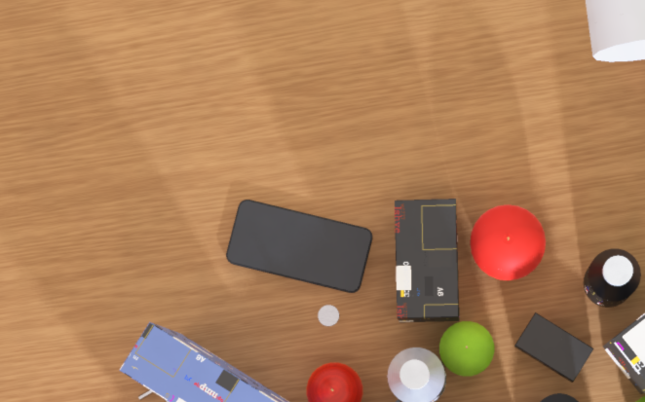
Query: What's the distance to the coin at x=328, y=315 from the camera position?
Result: 2.2 m
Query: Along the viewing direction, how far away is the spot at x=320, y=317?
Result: 2.2 m
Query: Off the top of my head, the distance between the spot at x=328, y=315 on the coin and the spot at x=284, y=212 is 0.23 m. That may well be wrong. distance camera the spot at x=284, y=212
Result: 2.21 m
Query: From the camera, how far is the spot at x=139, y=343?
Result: 2 m
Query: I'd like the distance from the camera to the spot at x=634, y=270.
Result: 2.05 m
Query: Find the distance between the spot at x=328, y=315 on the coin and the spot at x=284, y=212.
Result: 0.12 m
